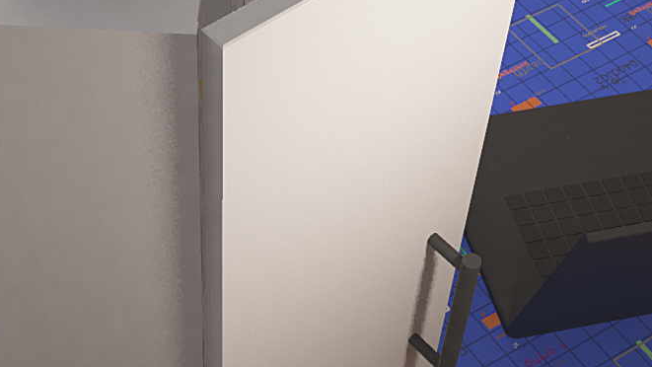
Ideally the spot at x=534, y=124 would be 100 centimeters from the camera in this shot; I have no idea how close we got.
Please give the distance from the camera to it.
130.3 centimeters
